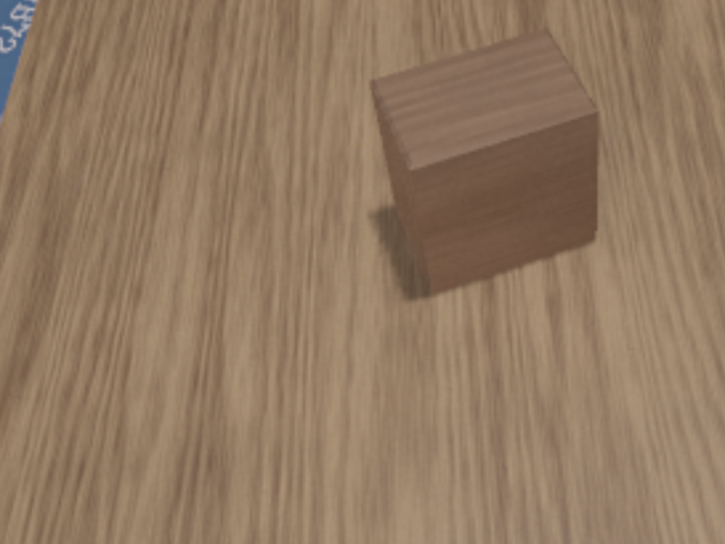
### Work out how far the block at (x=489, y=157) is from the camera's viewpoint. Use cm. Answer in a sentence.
The camera depth at the block at (x=489, y=157) is 32.1 cm.

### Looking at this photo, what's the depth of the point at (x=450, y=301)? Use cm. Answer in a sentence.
The z-distance from the camera to the point at (x=450, y=301) is 36.2 cm.

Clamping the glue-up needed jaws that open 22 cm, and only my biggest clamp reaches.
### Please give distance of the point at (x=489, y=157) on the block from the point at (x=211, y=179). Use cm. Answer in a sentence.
Measured point to point, the point at (x=489, y=157) on the block and the point at (x=211, y=179) are 12.9 cm apart.

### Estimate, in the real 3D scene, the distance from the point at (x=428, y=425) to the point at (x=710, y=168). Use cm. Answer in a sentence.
The segment joining the point at (x=428, y=425) and the point at (x=710, y=168) has a length of 13.9 cm.

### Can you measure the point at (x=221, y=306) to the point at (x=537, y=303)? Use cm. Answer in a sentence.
The distance from the point at (x=221, y=306) to the point at (x=537, y=303) is 10.5 cm.

